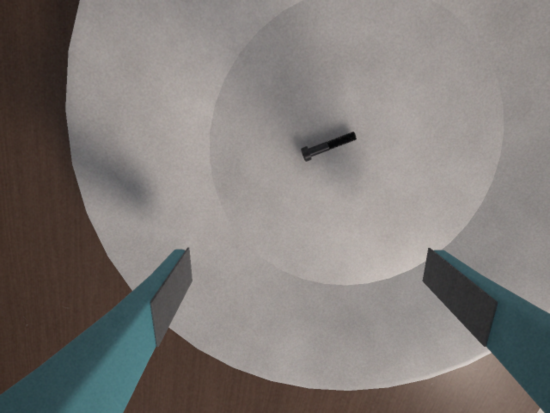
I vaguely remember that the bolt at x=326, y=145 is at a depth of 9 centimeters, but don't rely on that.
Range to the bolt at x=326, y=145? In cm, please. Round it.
12
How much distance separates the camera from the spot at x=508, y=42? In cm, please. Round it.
11
